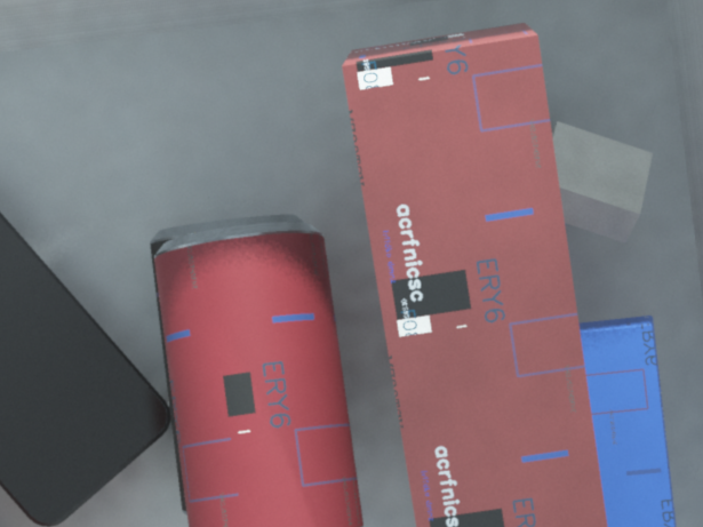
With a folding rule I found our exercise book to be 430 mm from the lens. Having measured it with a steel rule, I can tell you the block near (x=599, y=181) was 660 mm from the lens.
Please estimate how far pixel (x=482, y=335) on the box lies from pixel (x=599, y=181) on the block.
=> 116 mm
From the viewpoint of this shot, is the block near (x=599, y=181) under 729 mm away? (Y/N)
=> Y
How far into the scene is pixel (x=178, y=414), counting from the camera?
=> 618 mm
